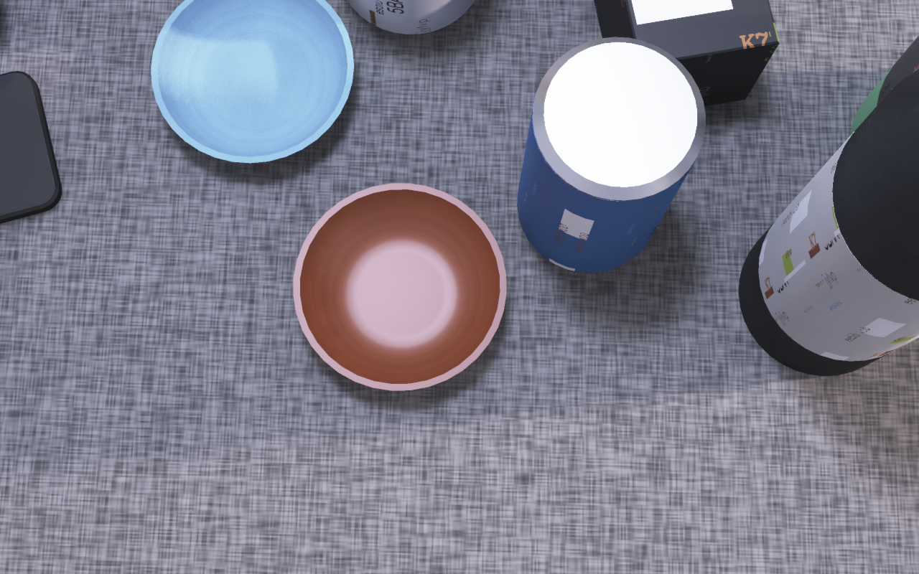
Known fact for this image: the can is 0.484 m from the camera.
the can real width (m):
0.064
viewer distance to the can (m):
0.484
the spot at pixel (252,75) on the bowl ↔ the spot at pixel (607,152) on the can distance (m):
0.209
